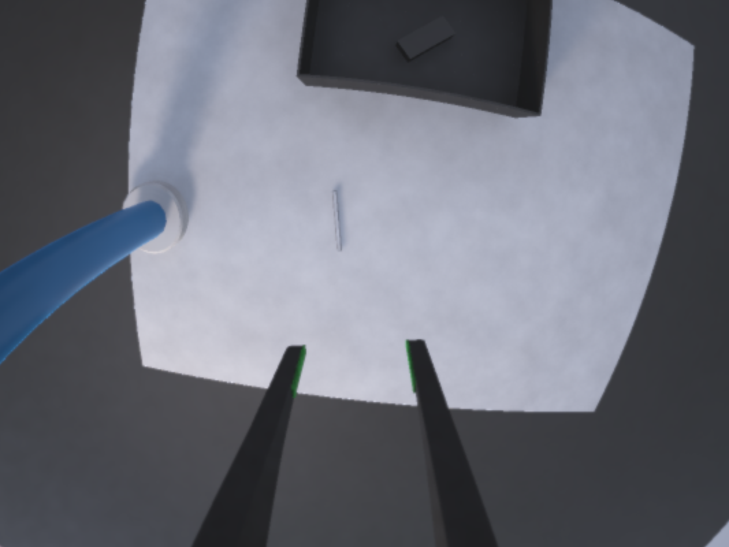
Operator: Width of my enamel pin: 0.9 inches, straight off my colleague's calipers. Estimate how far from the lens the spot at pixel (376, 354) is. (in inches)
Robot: 20.2
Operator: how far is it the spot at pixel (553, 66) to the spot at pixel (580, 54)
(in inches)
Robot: 1.8
